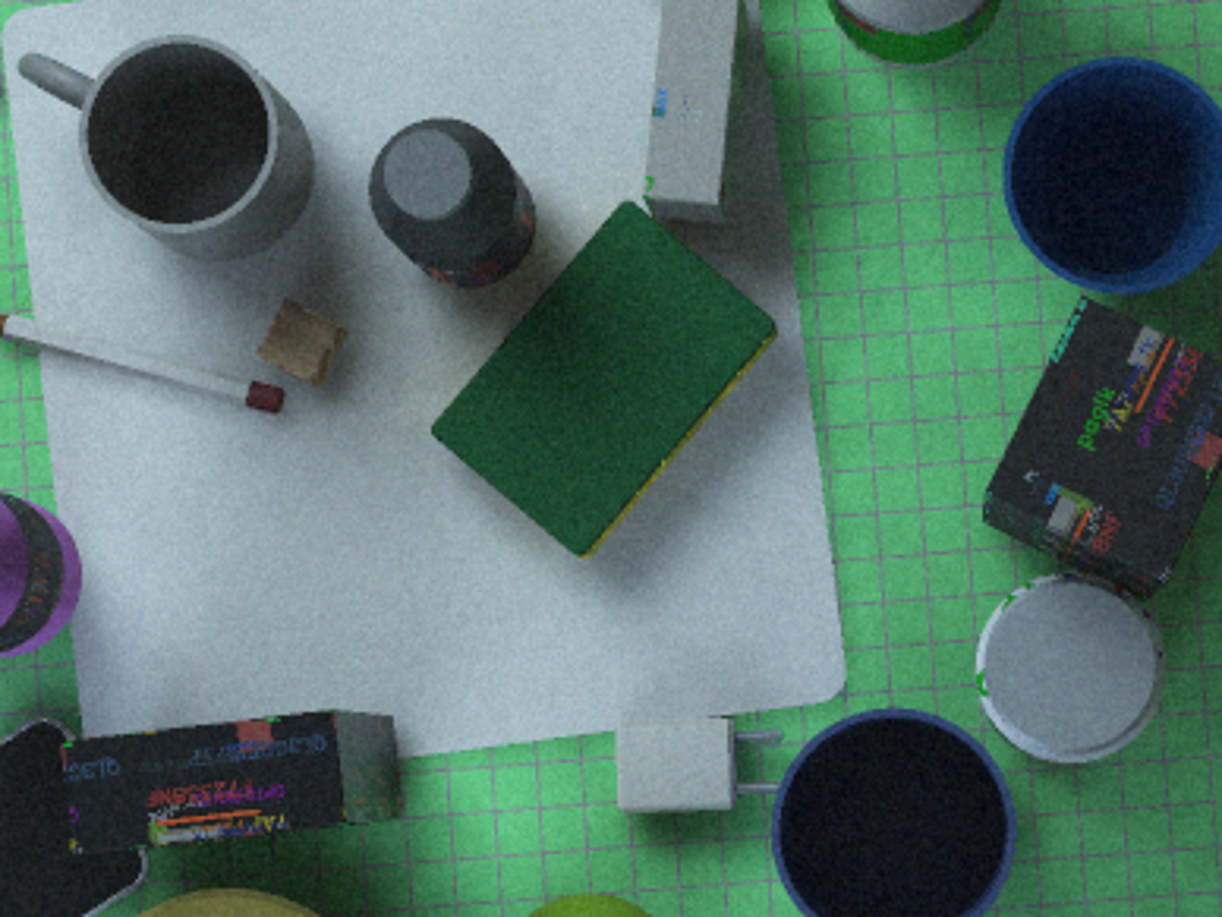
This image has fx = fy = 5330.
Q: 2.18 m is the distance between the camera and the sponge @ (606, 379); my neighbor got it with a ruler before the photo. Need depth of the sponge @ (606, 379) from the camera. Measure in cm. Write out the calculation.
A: Distance ~ 218.0 cm (your figure)
There's nothing to calculate: the depth is 218.0 cm.
